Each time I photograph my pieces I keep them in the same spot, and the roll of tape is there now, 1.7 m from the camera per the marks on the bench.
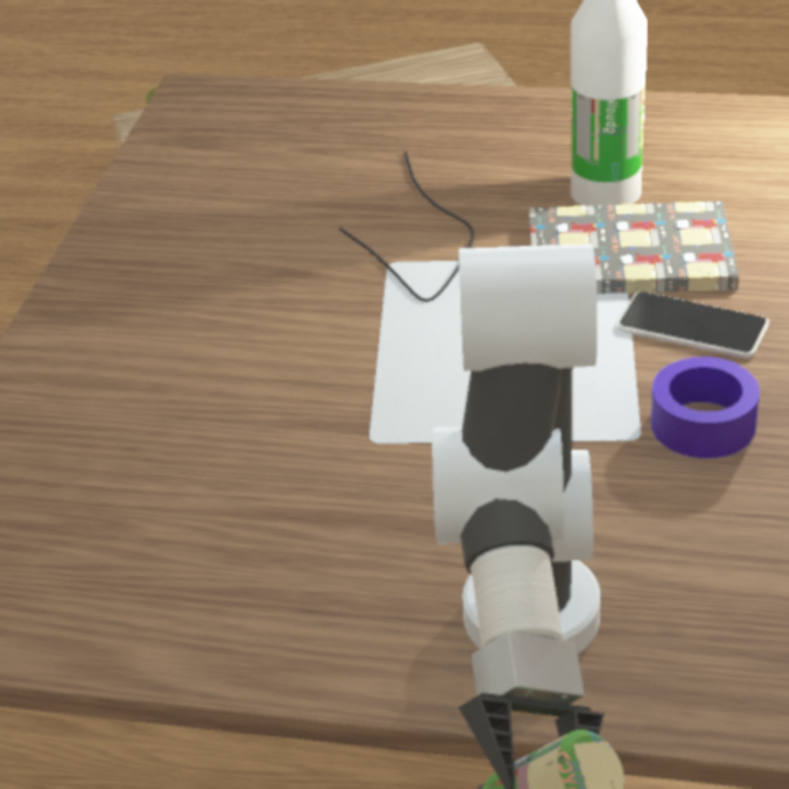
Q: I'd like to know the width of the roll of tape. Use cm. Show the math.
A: Depth = 170.0 cm (your figure)
Endpoints: (651, 407), (756, 407)
Size in the image = 756 - 651 = 105 px
Focal length ≈ 1700 px
Physical size = depth * size in the image / focal length = 170.0 * 105 / 1700 = 10.5 cm
